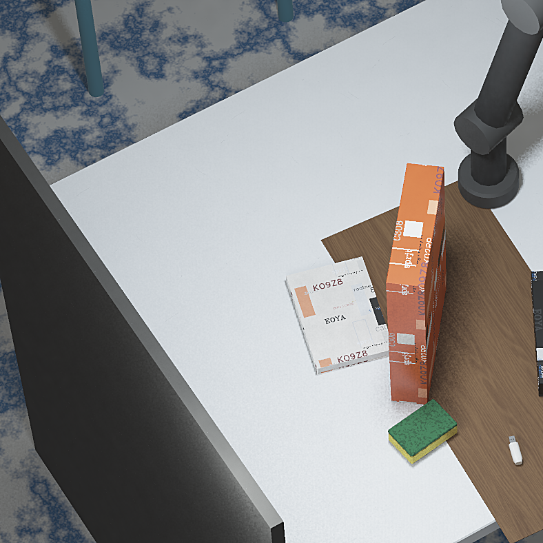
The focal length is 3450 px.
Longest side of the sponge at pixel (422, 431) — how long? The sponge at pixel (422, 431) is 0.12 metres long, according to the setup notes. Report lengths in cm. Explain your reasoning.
True size = 12.0 cm (your figure)
So the length is 12.0 cm.
